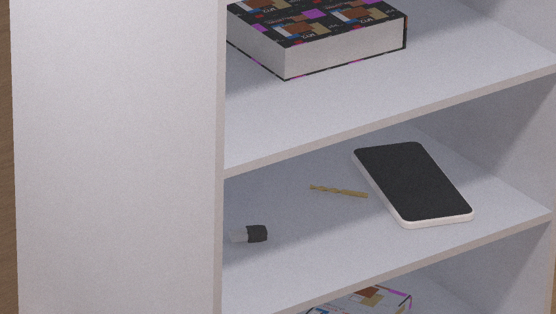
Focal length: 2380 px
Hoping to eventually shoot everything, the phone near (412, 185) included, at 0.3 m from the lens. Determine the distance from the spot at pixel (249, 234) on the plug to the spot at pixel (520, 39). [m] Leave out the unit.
0.3
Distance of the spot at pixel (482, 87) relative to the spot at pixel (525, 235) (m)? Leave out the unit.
0.22
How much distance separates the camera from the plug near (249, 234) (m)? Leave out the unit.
2.09
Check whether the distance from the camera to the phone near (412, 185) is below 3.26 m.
yes
